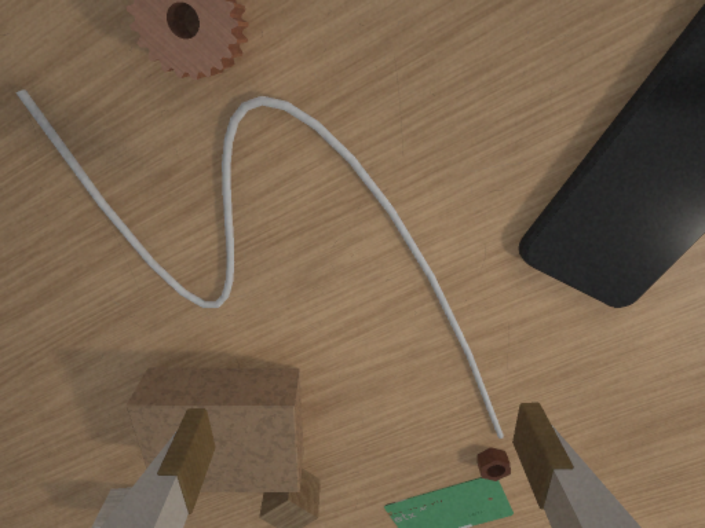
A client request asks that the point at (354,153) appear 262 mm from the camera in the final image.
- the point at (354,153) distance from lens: 189 mm
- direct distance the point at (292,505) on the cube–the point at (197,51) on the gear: 257 mm
